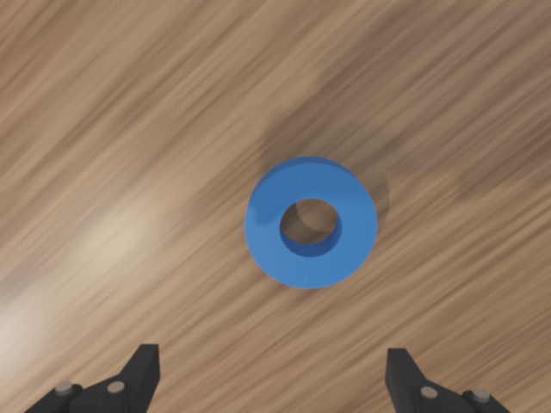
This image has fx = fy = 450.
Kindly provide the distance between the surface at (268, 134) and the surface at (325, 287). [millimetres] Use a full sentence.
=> A straight line from the surface at (268, 134) to the surface at (325, 287) would be 94 mm long.
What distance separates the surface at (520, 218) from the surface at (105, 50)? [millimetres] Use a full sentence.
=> The distance from the surface at (520, 218) to the surface at (105, 50) is 236 mm.
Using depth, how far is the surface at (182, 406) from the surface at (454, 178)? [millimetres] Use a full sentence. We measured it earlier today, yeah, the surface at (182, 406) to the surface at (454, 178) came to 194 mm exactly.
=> Between the surface at (182, 406) and the surface at (454, 178), the distance is 194 mm.
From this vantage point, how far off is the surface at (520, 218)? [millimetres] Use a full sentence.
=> The surface at (520, 218) has a depth from the camera of 224 mm.
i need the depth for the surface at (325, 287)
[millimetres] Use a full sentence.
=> Seen from the camera, the surface at (325, 287) lies at a depth of 235 mm.
